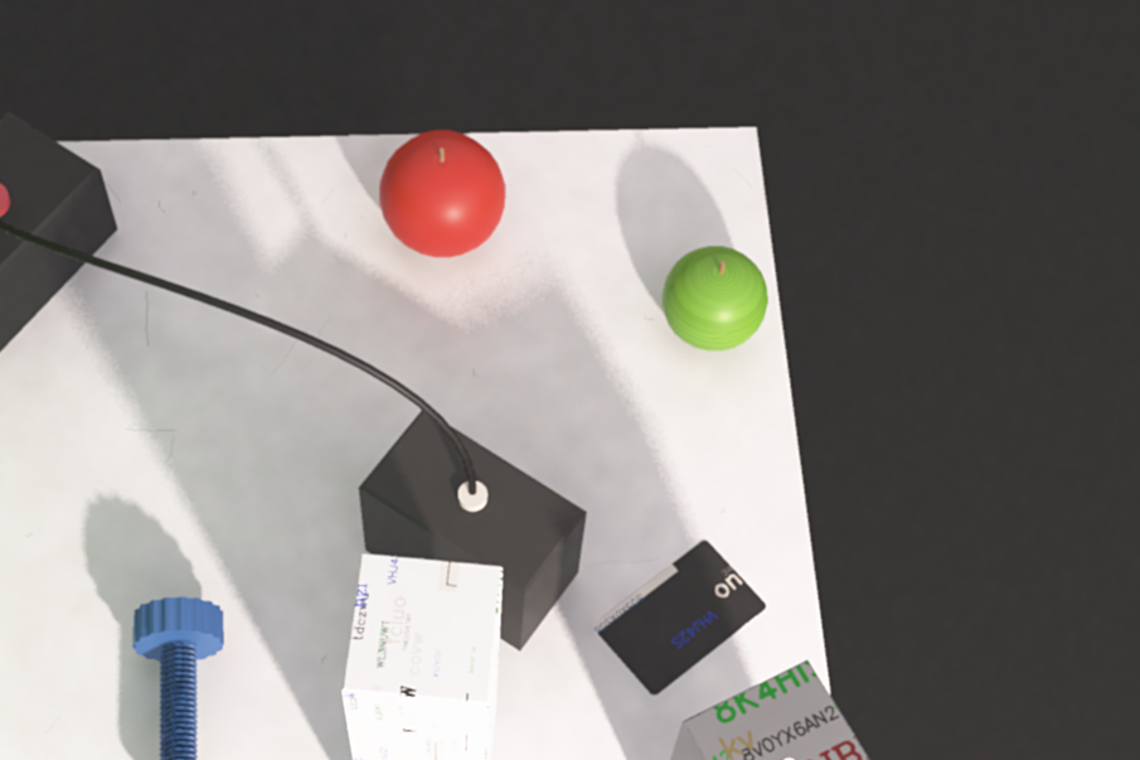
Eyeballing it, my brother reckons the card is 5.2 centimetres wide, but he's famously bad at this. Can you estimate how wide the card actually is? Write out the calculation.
Depth ≈ 106.2 cm
Opposite edges: (650, 579), (708, 652)
Span in the image = √((708 − 650)² + (652 − 579)²) = 93 px
Focal length ≈ 1890 px
True span = depth × span in the image / focal length = 106.2 × 93 / 1890 = 5.2 cm
